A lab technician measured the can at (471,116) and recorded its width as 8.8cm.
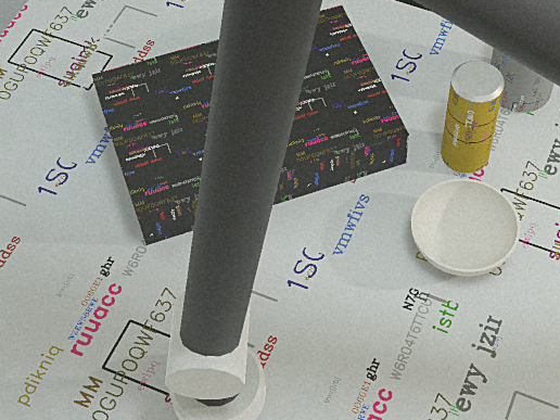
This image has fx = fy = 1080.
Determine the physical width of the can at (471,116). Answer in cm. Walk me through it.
True size ≈ 8.8 cm, as given
So the width is 8.8 cm.
